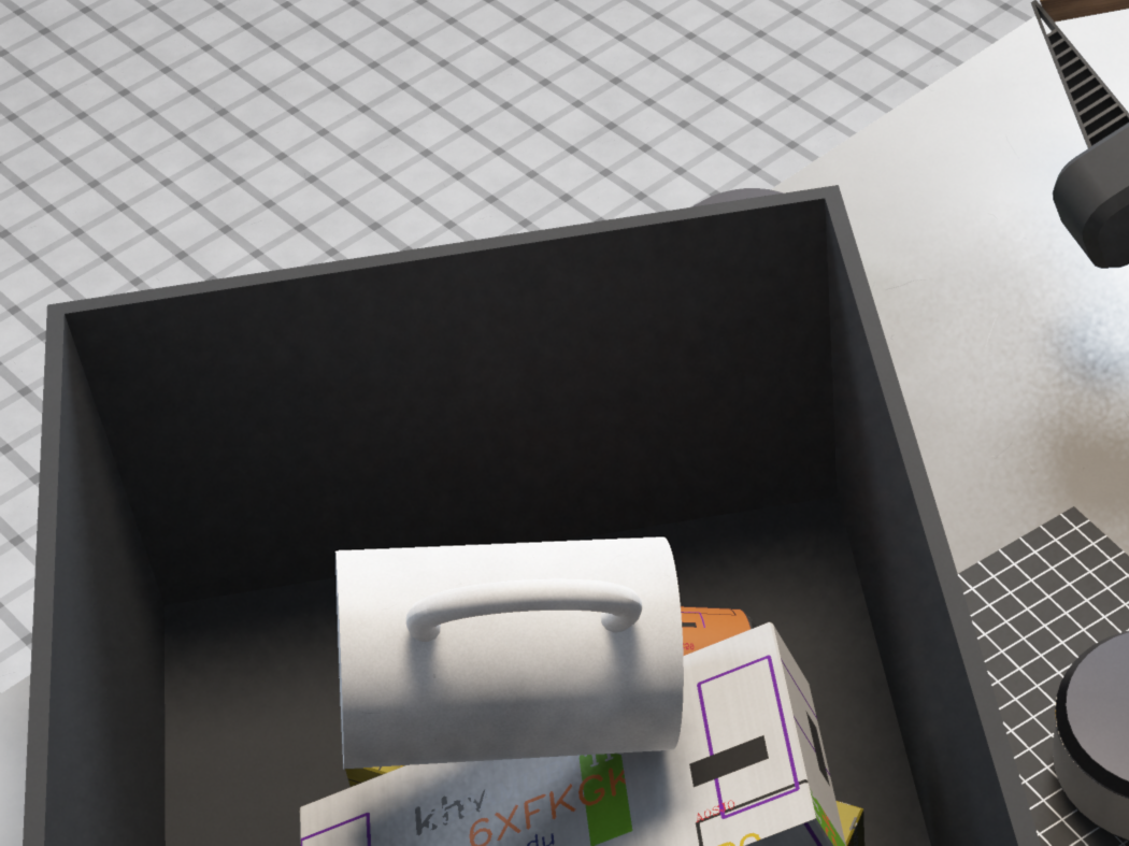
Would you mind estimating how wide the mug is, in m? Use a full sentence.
The mug measures 0.072 m across.

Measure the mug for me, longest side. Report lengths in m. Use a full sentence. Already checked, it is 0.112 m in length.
The true length of the mug, not its pixel size, is 0.112 m.

